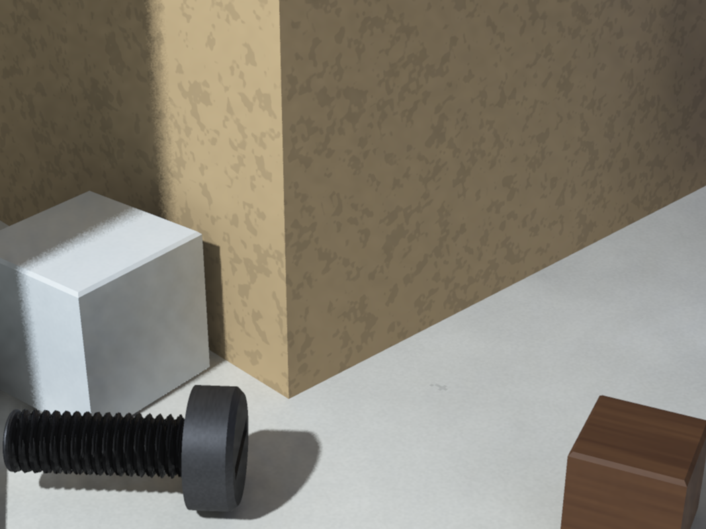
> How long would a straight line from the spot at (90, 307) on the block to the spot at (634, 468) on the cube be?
105 millimeters
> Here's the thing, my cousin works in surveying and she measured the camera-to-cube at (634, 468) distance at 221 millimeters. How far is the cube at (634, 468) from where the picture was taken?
221 millimeters
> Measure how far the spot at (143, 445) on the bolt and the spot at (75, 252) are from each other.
46 millimeters
